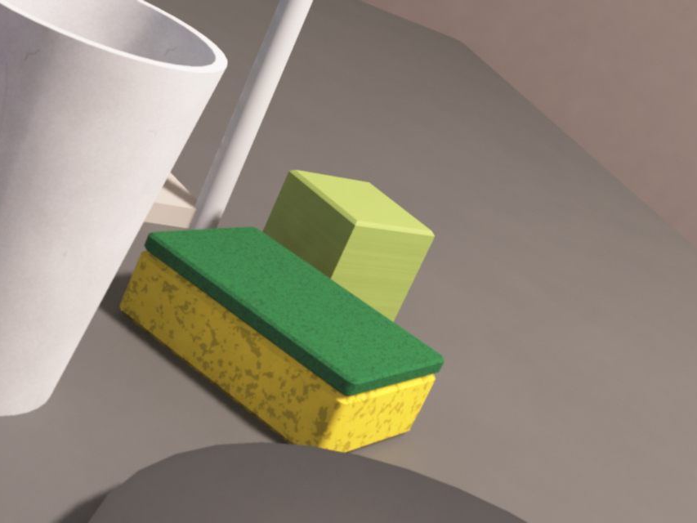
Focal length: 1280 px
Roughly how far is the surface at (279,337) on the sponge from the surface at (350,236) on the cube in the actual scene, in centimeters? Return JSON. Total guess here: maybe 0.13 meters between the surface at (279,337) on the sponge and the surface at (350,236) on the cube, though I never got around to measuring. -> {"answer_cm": 9.3}
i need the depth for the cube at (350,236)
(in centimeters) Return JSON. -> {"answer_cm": 47}
